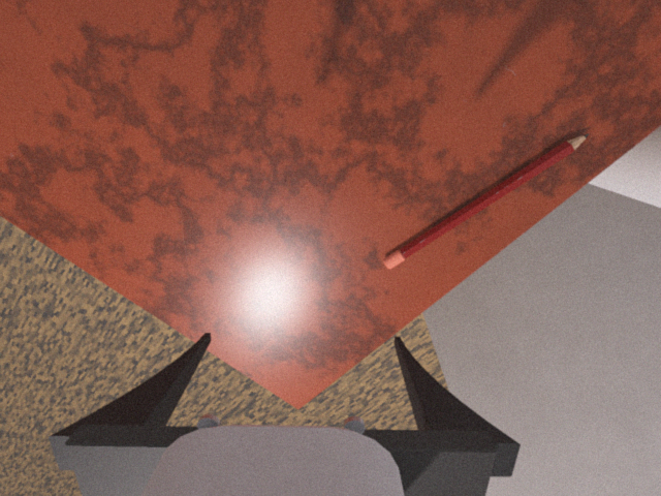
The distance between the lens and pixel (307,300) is 26cm.
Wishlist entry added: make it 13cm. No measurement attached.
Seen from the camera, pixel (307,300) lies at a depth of 26cm.
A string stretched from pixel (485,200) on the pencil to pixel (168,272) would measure 25cm.
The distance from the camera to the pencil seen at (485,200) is 21cm.
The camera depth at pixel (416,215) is 23cm.
